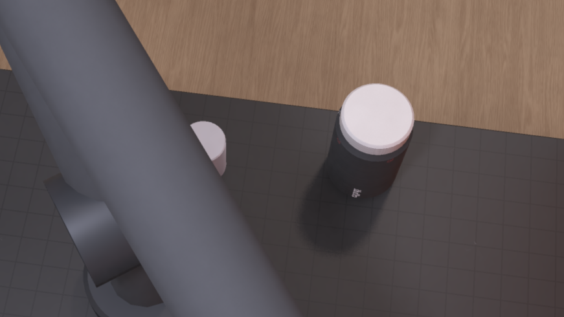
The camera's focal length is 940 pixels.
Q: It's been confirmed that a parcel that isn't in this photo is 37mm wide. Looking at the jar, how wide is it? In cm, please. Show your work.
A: Depth: about 72.8 cm
Endpoints: (334, 126), (404, 154)
Span in the image = sqrt((404 - 334)^2 + (154 - 126)^2) = 75 px
True span = depth * span in the image / focal length = 72.8 * 75 / 940 = 5.8 cm
